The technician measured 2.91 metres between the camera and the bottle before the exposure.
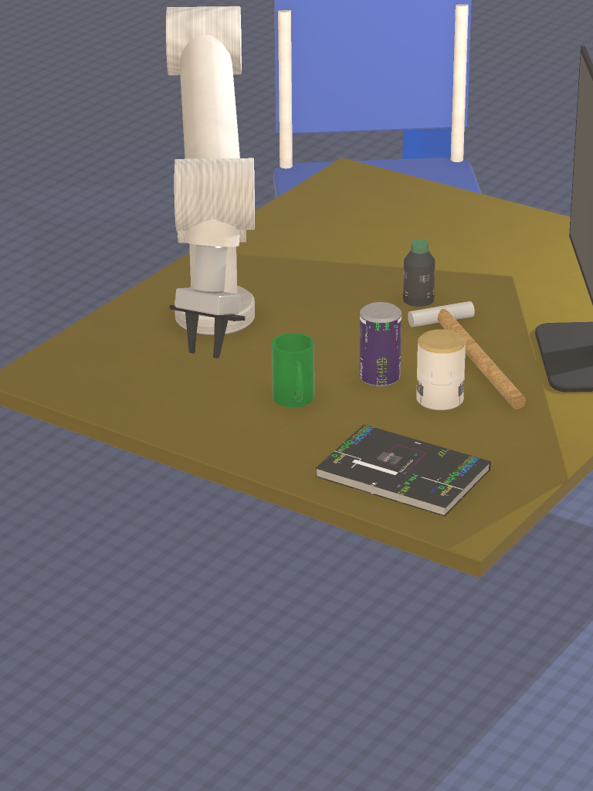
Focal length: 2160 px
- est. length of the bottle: 0.09 metres
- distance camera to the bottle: 2.91 metres
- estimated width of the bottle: 0.04 metres
